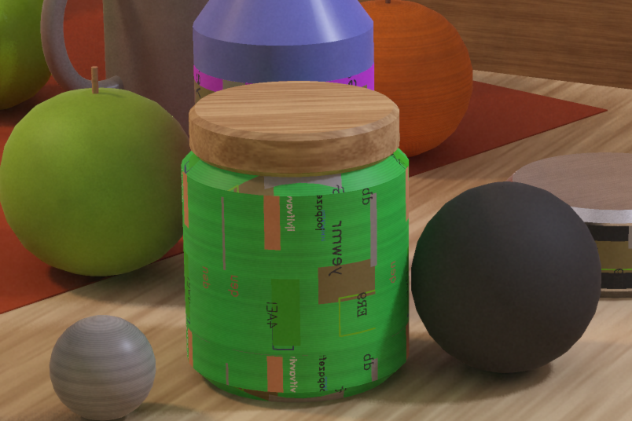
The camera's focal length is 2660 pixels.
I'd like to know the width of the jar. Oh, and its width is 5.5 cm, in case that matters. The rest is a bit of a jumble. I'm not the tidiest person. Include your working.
Actual span ≈ 5.5 cm, as given
Answer: 5.5 cm
